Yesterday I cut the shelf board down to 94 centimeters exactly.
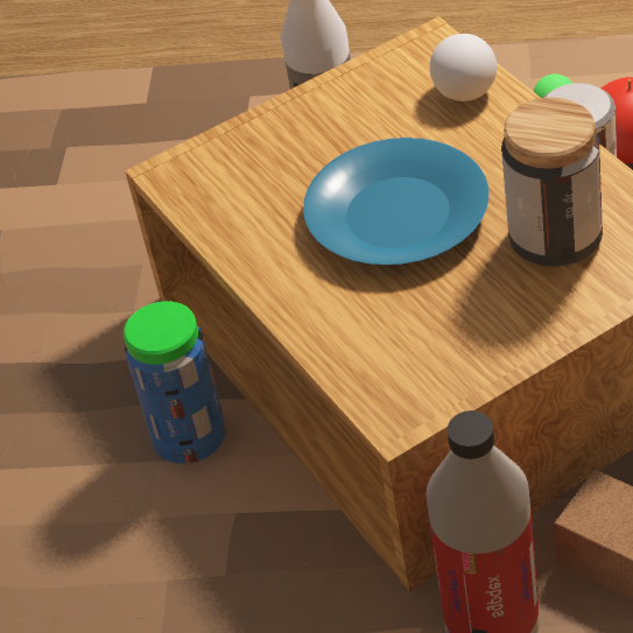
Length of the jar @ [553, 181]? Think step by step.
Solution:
Depth ~ 132.2 cm
Endpoints: (546, 99), (560, 265)
Apparent size = sqrt((560 - 546)**2 + (265 - 99)**2) = 167 px
Focal length ~ 1770 px
True size = depth * apparent size / focal length = 132.2 * 167 / 1770 = 12.5 cm
